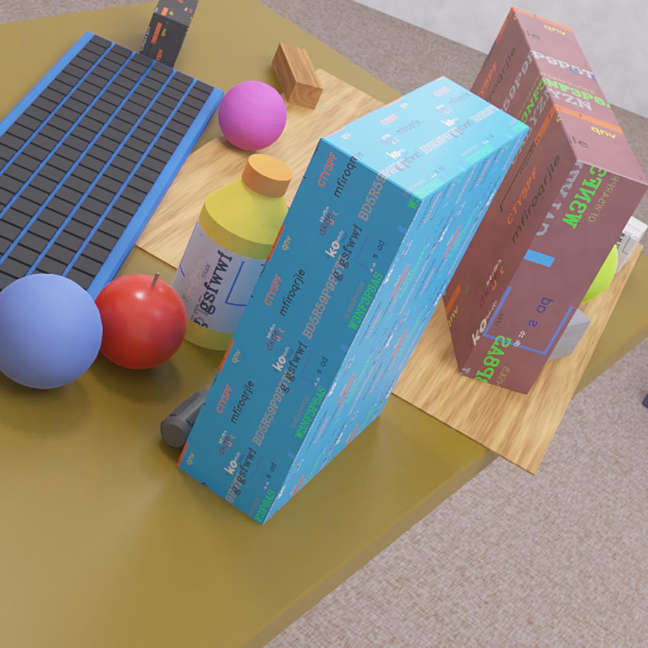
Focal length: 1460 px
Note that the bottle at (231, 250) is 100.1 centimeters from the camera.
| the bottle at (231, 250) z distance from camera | 100.1 centimeters |
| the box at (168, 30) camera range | 136.6 centimeters |
